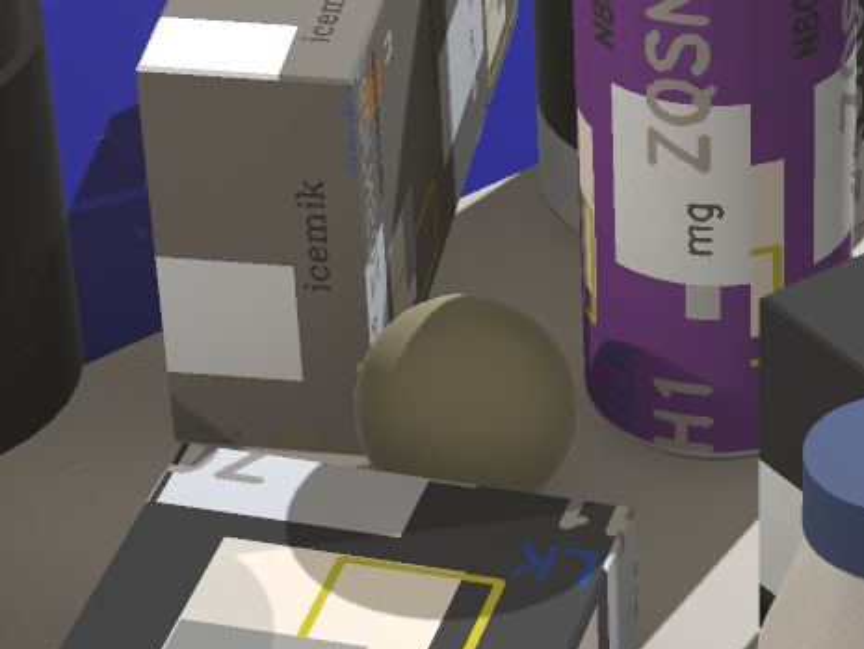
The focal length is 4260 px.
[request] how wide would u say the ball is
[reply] 4.1 centimetres
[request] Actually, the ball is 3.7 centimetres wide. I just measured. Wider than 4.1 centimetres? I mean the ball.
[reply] No
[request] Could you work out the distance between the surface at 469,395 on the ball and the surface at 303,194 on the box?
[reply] 4.5 centimetres
